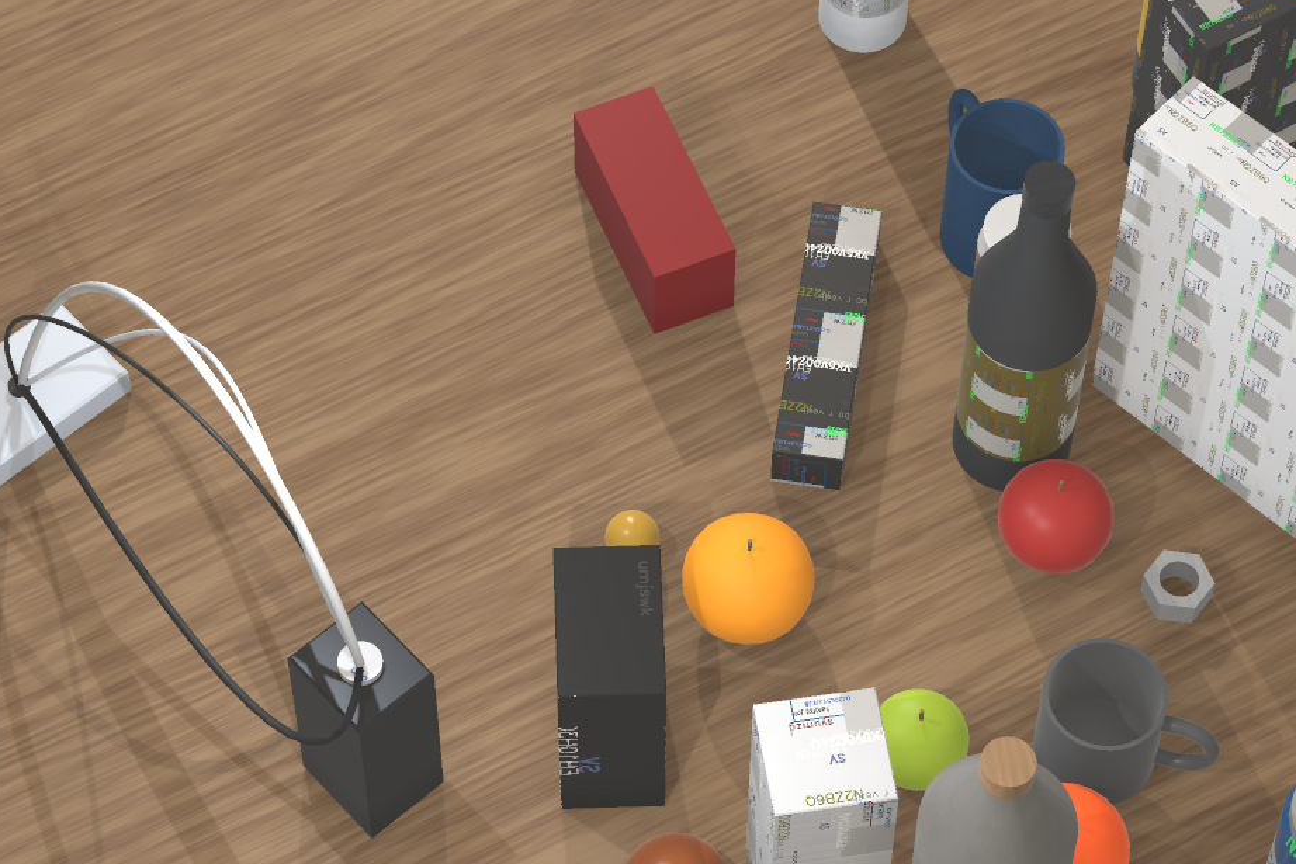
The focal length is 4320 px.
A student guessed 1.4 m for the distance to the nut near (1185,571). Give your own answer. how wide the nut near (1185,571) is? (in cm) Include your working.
Distance from the camera ~ 268.8 cm
Opposite edges: (1141, 582), (1212, 590)
Size in pixels = sqrt((1212 - 1141)**2 + (590 - 582)**2) = 71 px
Physical size = distance from the camera * size in pixels / focal length = 268.8 * 71 / 4320 = 4.4 cm
